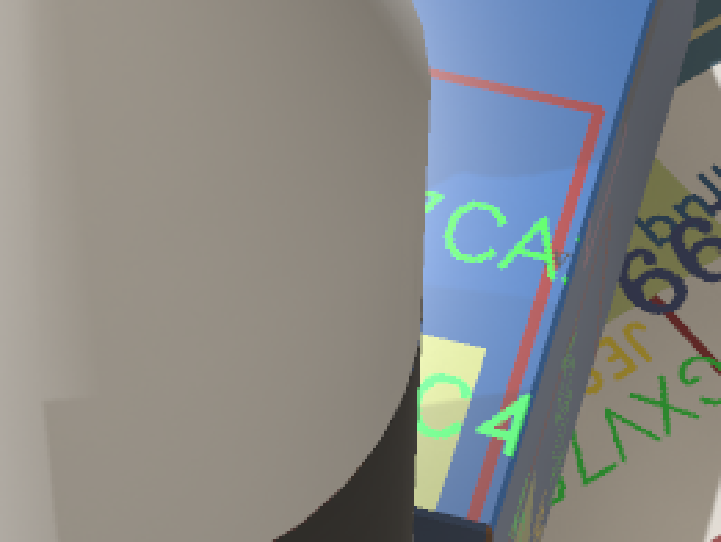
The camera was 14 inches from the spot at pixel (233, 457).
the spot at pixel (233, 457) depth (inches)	14
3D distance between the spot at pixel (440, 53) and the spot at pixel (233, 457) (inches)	7
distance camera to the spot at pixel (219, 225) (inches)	13.2
